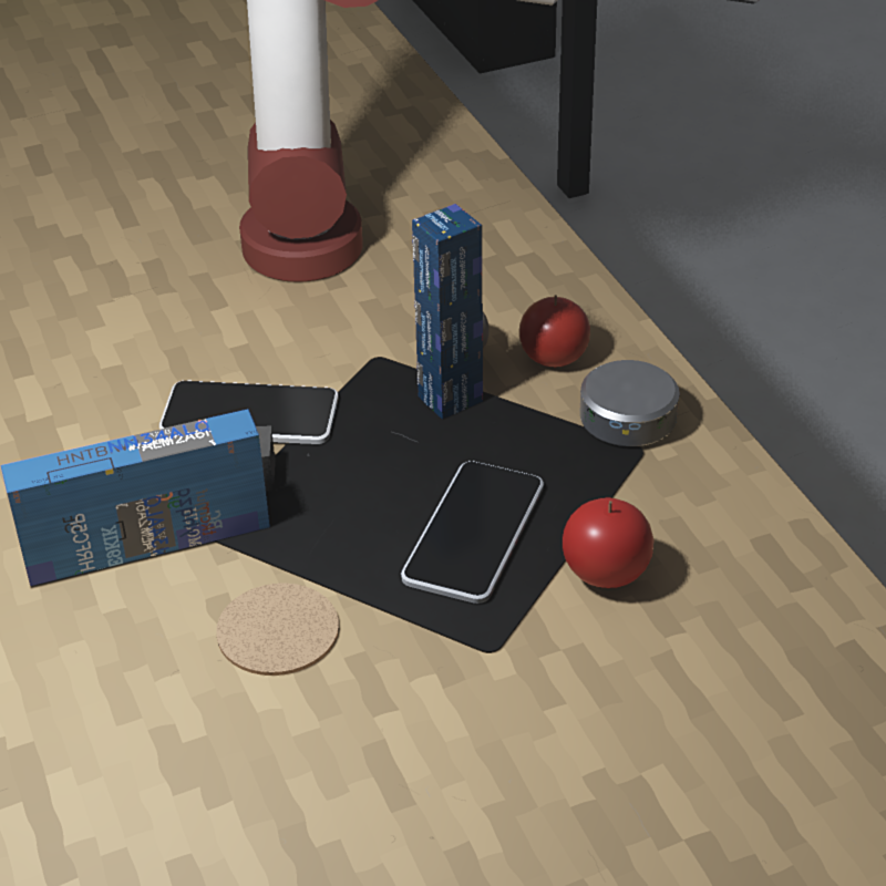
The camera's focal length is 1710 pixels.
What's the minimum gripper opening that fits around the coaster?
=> The width of the coaster is 0.09 m.
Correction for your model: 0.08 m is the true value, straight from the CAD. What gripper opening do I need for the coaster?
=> Edge to edge, the coaster spans 0.08 m.
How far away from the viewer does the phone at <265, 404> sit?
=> The scene depth at the phone at <265, 404> is 1.29 m.
